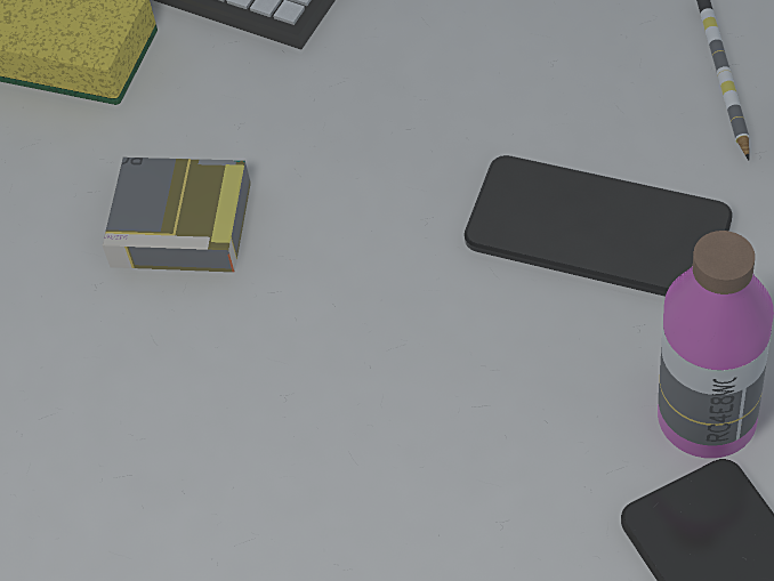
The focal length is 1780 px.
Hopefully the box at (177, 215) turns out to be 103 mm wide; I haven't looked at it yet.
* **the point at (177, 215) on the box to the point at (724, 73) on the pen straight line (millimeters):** 367
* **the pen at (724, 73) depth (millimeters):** 1158
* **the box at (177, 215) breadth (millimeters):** 86
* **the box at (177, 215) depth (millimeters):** 1128
